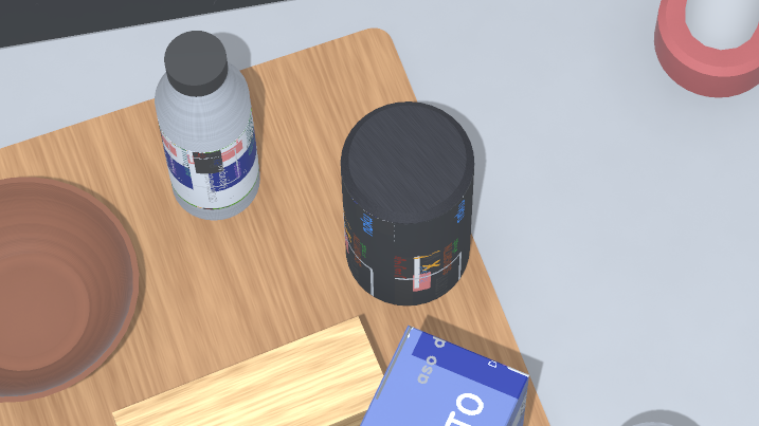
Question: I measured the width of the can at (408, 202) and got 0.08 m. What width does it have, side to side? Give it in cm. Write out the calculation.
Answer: True size ≈ 8.0 cm, as given
No estimate is needed, so the answer is 8.0 cm.
